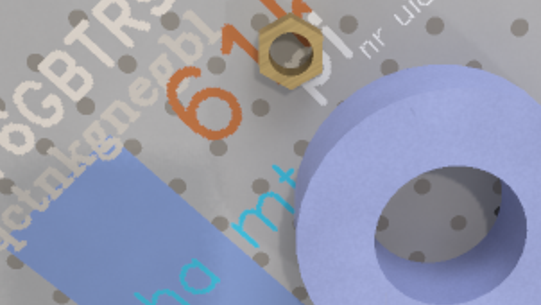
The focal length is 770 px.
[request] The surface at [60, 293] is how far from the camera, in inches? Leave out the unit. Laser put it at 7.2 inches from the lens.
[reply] 7.2
